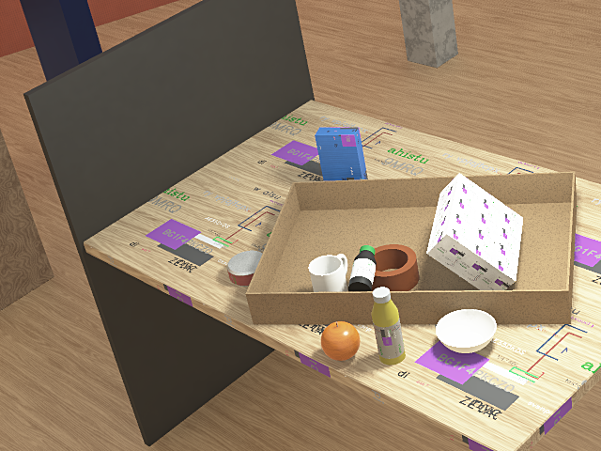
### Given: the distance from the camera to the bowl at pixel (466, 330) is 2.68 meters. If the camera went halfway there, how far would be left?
1.34 meters.

